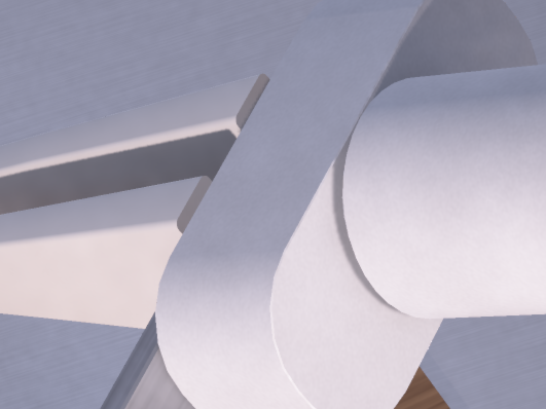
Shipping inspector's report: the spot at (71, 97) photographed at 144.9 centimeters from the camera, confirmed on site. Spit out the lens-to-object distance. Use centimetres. 144.9
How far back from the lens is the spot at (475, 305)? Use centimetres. 81.6
